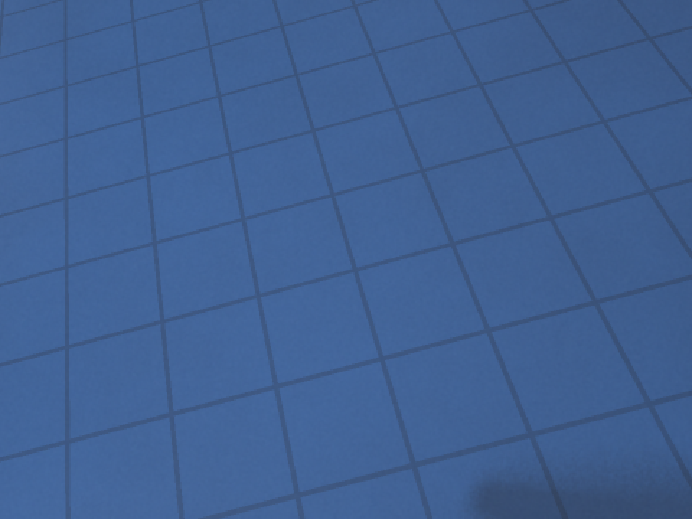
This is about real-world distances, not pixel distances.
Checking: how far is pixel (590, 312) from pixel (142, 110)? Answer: The 3D distance between pixel (590, 312) and pixel (142, 110) comes to 15.9 cm.
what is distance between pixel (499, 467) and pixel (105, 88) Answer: Going straight from pixel (499, 467) to pixel (105, 88) covers 18.5 cm.
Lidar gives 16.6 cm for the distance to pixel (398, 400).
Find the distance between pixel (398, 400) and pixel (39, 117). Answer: Between pixel (398, 400) and pixel (39, 117), the distance is 16.6 cm.
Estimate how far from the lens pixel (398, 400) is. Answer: The scene depth at pixel (398, 400) is 16.6 cm.
